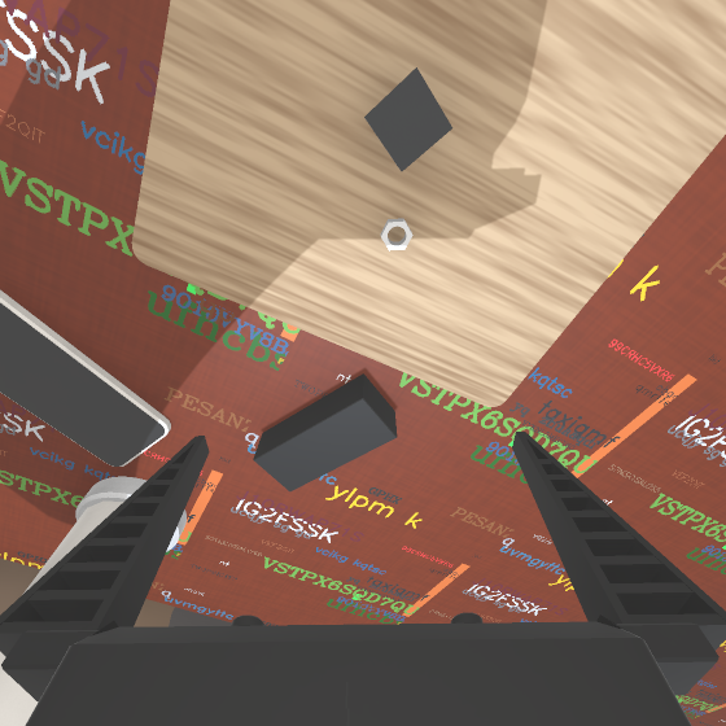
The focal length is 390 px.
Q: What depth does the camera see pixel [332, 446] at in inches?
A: About 11 in
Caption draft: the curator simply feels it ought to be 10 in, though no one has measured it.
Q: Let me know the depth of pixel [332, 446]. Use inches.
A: About 11 in
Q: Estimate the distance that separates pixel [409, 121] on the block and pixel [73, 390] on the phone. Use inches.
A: About 11.4 in
